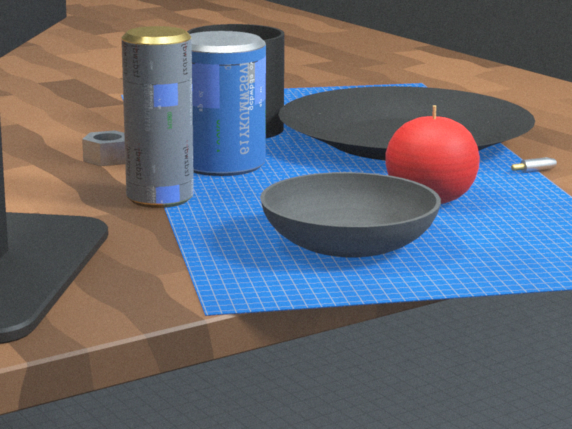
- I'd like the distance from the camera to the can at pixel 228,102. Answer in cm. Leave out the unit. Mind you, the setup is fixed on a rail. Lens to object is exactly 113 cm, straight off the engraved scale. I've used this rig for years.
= 113
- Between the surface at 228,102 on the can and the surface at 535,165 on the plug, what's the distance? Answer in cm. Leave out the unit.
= 27
